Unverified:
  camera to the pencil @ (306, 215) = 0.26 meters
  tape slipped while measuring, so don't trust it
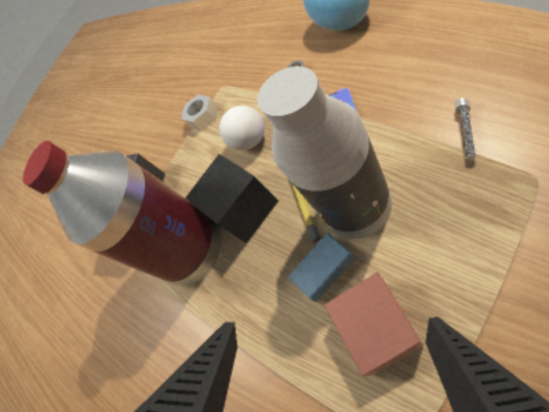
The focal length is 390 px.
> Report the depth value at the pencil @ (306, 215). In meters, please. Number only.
0.287
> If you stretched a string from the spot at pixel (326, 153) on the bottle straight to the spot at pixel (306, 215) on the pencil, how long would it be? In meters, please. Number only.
0.107
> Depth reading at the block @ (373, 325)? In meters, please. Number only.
0.212
